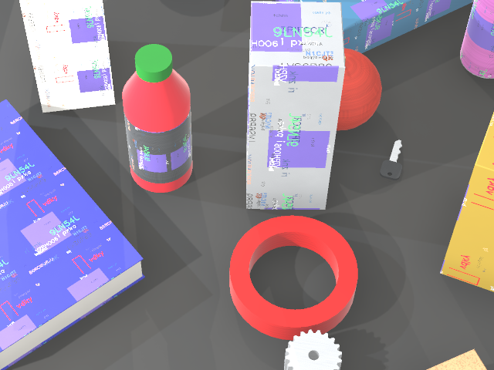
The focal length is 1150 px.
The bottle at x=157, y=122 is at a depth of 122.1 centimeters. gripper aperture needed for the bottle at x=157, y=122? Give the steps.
Depth ~ 122.1 cm (from the question)
Opposite edges: (125, 121), (189, 115)
Size in pixels = sqrt((189 - 125)**2 + (121 - 115)**2) = 64 px
True size = depth * size in pixels / focal length = 122.1 * 64 / 1150 = 6.8 cm
